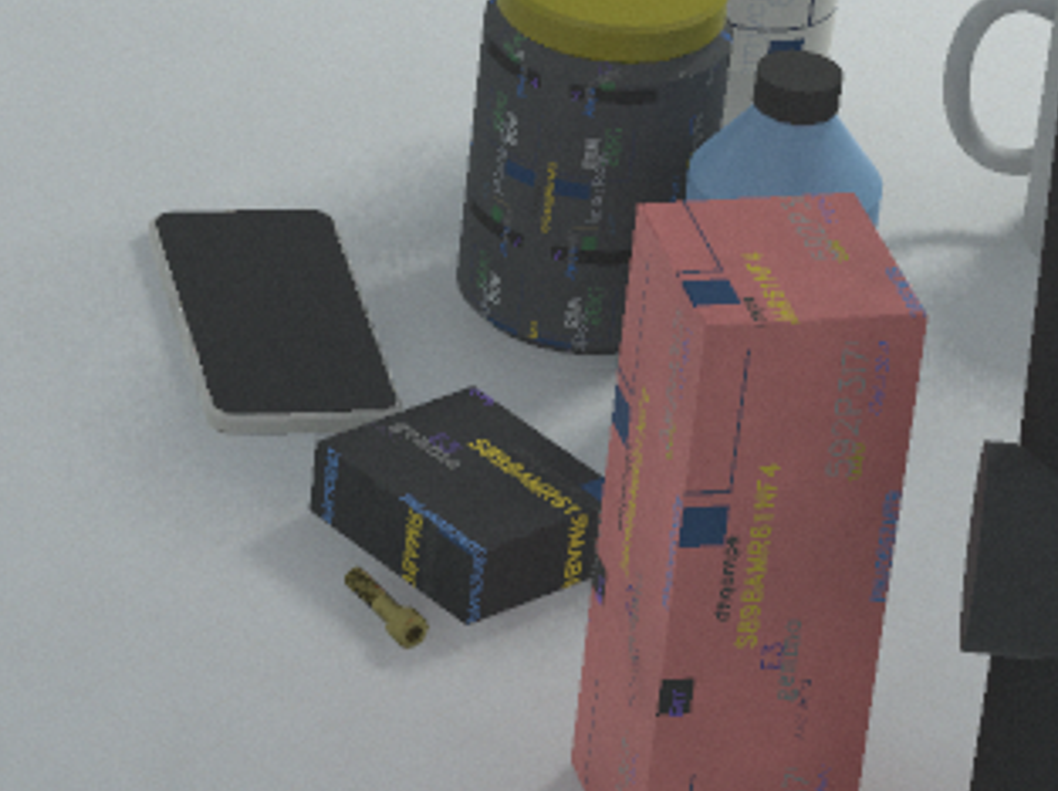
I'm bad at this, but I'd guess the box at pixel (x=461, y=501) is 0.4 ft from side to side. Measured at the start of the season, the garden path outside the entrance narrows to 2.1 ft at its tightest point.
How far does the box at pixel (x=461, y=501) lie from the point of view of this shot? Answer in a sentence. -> Measured from the camera, the box at pixel (x=461, y=501) is 8.2 ft away.
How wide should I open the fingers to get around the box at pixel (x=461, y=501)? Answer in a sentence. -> The width across the box at pixel (x=461, y=501) works out to 0.3 ft.
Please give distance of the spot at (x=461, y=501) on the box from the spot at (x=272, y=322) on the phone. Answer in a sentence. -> A straight line from the spot at (x=461, y=501) on the box to the spot at (x=272, y=322) on the phone would be 0.5 ft long.
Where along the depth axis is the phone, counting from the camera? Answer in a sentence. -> The z-distance from the camera to the phone is 8.6 ft.
